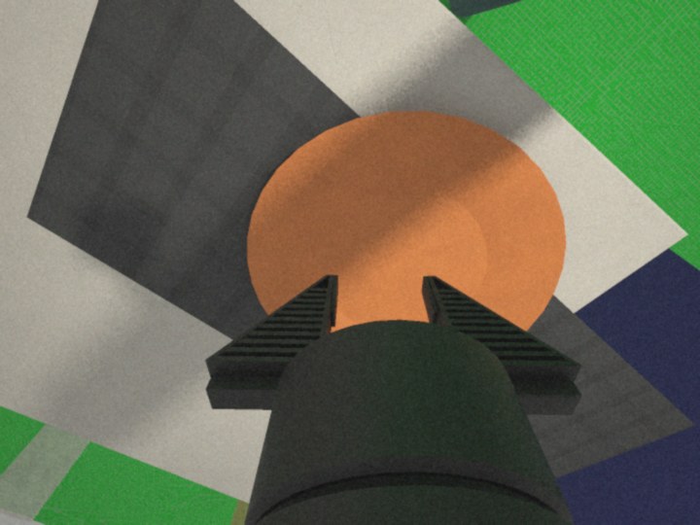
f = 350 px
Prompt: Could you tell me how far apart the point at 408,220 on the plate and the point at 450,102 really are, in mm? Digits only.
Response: 88

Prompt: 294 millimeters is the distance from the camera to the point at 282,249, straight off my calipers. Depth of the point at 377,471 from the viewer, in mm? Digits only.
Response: 56

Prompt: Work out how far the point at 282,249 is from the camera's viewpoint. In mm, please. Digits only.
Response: 294

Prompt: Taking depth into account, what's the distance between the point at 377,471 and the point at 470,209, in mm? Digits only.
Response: 242

